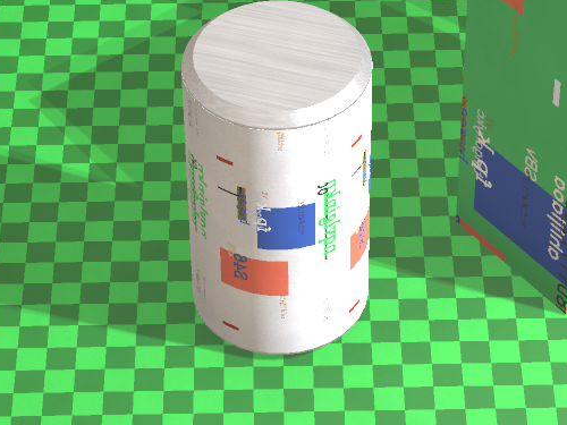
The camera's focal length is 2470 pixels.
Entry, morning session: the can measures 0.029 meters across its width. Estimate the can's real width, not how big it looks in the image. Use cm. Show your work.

True size ≈ 2.9 cm, as given
Answer: 2.9 cm
